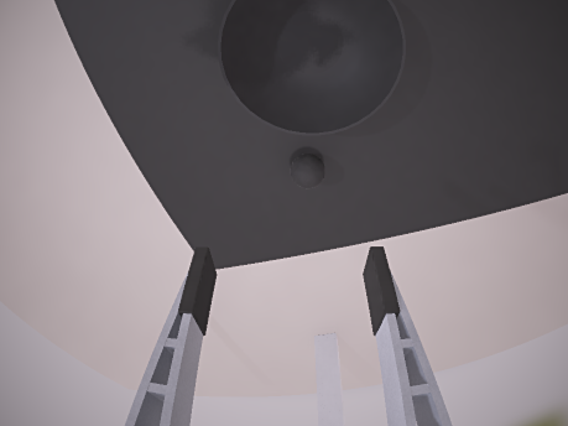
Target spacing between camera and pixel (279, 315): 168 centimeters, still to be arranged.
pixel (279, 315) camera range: 226 centimeters
